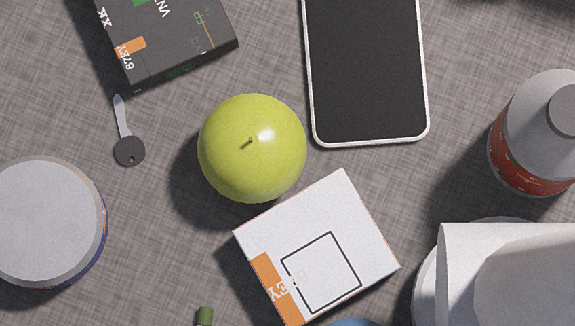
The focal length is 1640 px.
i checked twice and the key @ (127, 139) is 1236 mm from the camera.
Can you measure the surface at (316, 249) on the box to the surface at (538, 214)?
Straight line: 172 mm.
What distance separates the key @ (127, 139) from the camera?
Depth: 1236 mm.
